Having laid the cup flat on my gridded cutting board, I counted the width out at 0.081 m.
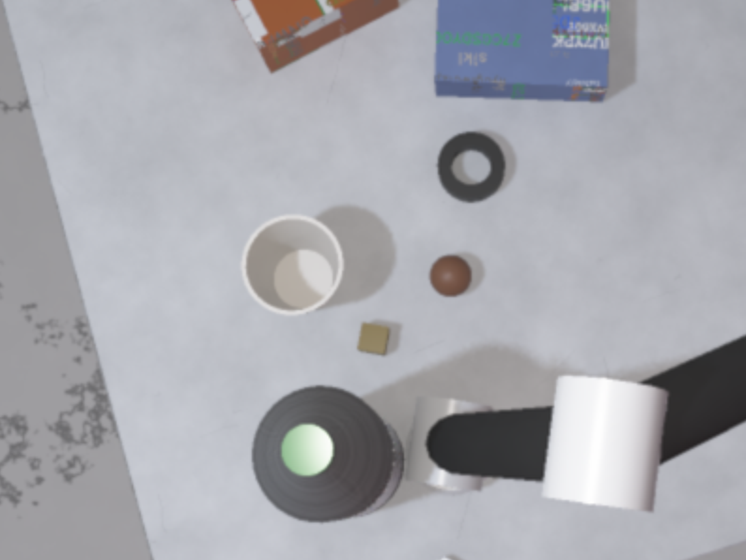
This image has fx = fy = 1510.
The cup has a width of 0.081 m.
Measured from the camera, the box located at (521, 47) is 1.21 m away.
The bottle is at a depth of 0.9 m.
